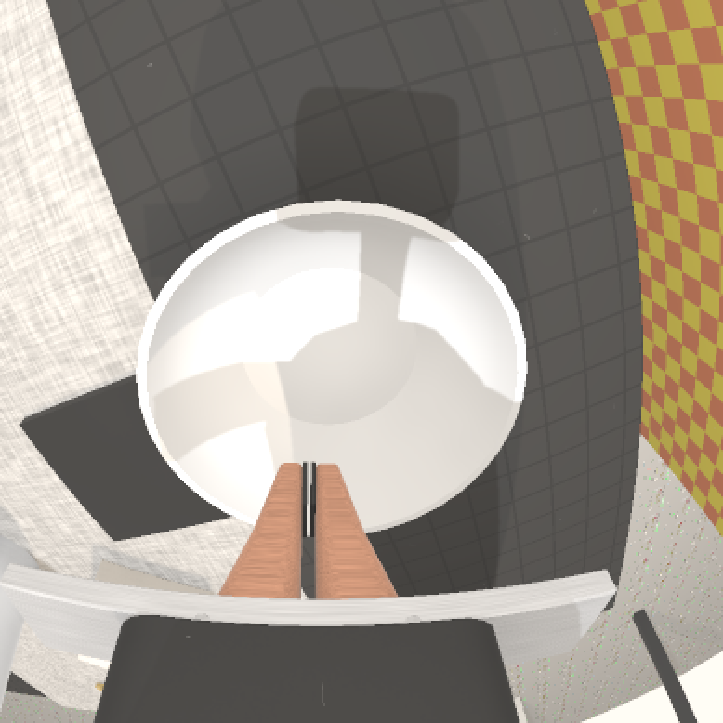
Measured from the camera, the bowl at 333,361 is 172mm away.
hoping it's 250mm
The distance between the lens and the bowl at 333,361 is 172mm.
